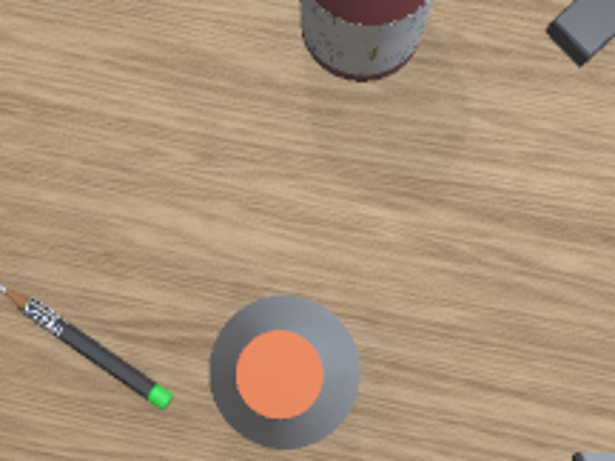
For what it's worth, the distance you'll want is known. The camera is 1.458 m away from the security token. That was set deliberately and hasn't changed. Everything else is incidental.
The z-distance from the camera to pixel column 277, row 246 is 0.576 m.
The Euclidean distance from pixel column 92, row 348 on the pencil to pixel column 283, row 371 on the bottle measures 0.203 m.
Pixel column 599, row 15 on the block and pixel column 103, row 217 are 0.275 m apart.
